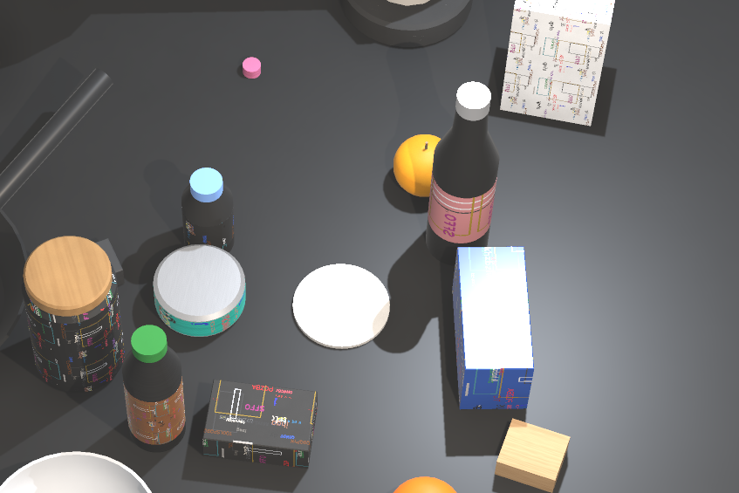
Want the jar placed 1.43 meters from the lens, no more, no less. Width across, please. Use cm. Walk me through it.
Distance: about 197.5 cm
Endpoints: (28, 321), (119, 306)
Apparent size = sqrt((119 - 28)^2 + (321 - 306)^2) = 92 px
Focal length: about 2260 px
True size = distance * apparent size / focal length = 197.5 * 92 / 2260 = 8.0 cm
